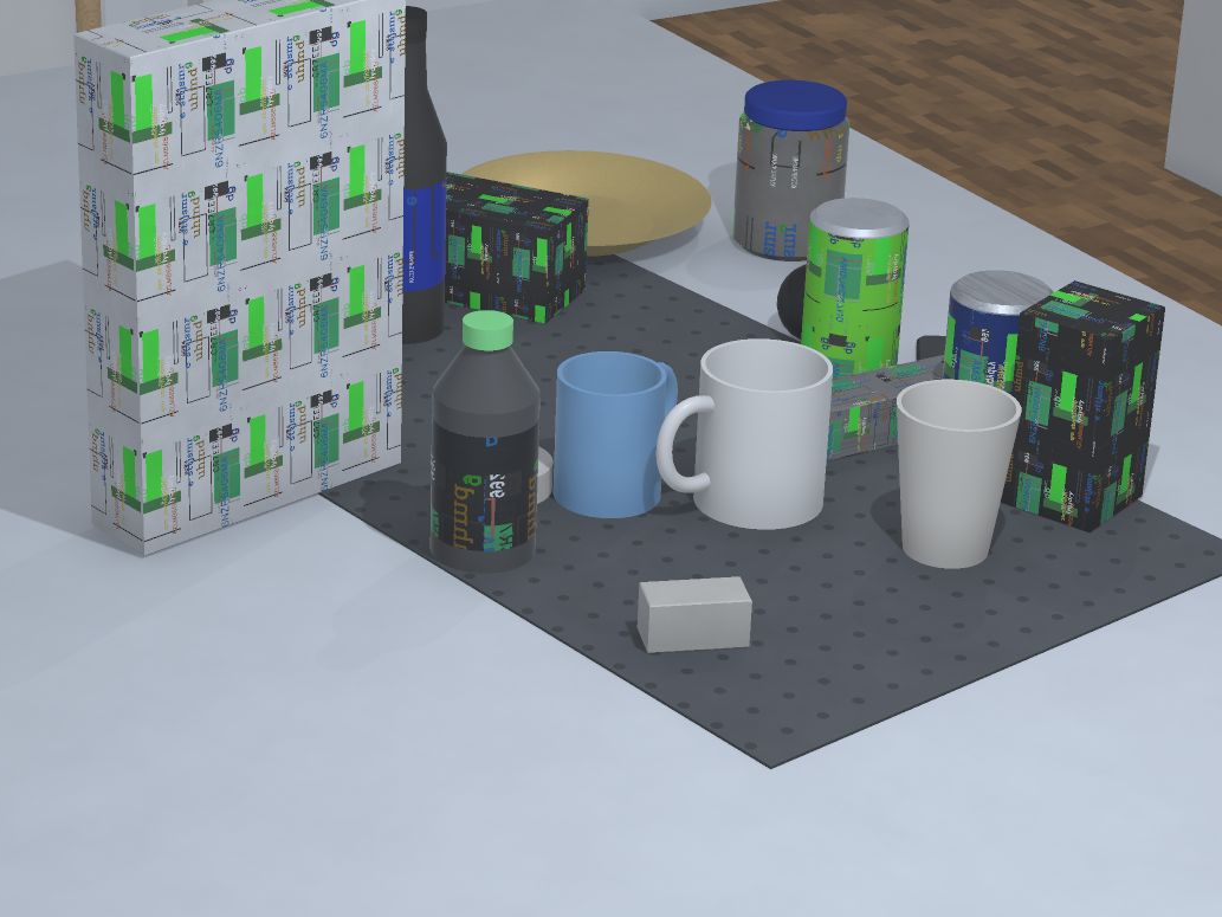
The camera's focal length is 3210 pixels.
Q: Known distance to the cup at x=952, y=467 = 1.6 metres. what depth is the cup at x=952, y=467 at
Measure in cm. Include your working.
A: Distance ~ 160.0 cm (from the question)
So the depth is 160.0 cm.
